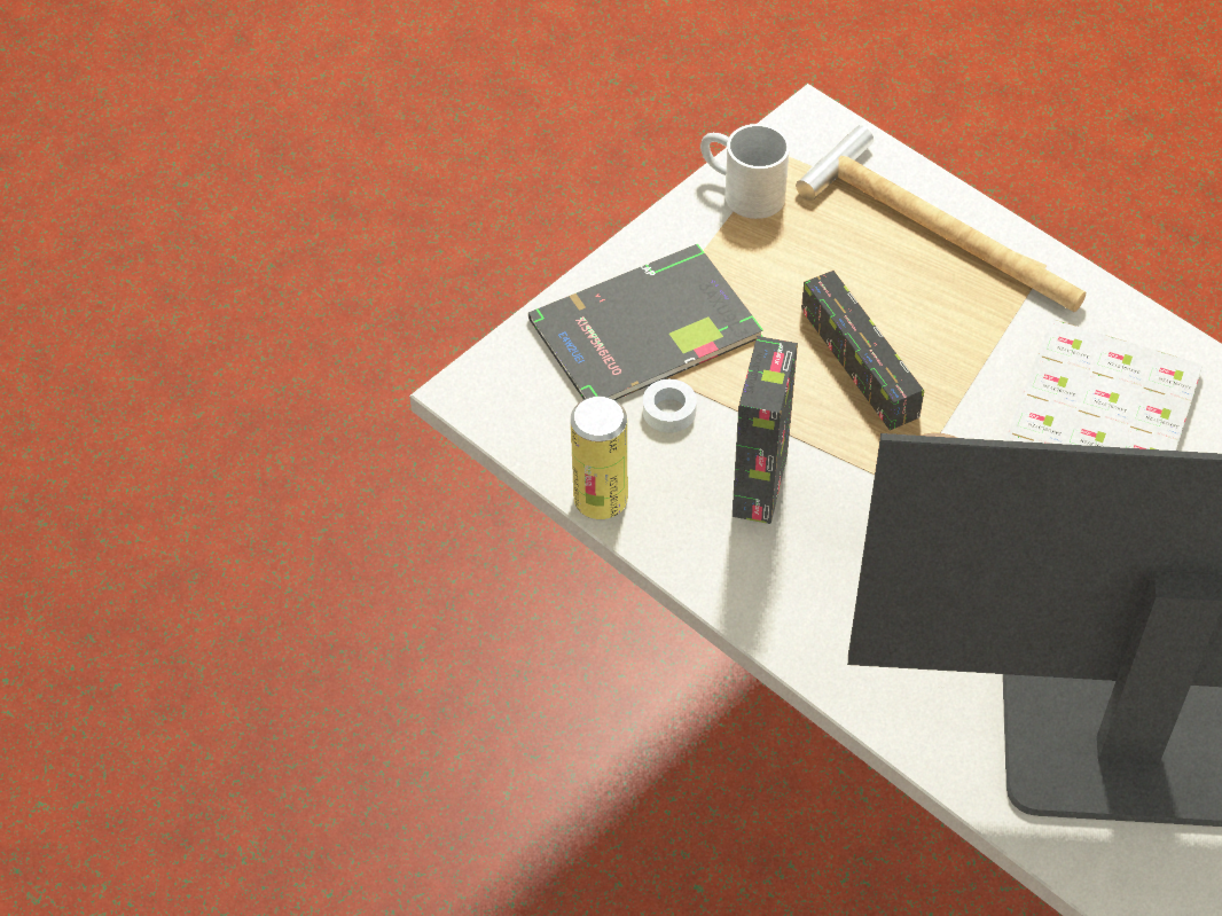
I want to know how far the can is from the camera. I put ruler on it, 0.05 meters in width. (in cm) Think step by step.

Real span: about 5.0 cm, as given
Edges: (572, 459), (627, 457)
Span in the image = sqrt((627 - 572)^2 + (459 - 457)^2) = 55 px
Focal length: about 2130 px
Depth = focal length * real span / span in the image = 2130 * 5.0 / 55 = 193.6 cm
